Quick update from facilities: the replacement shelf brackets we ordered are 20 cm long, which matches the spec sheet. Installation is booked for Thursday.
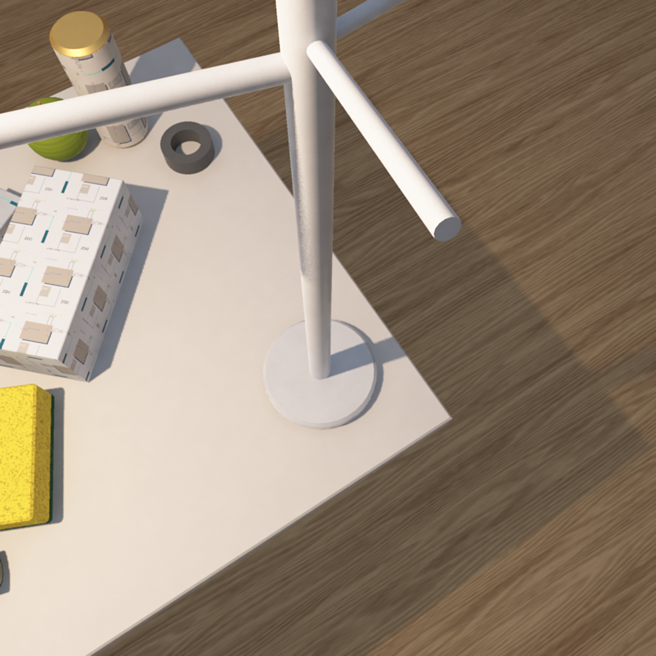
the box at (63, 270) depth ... 53 cm
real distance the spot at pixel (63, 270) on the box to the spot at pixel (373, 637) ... 105 cm
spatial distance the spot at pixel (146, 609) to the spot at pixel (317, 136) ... 42 cm
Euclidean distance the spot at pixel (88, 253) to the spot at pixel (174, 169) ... 16 cm
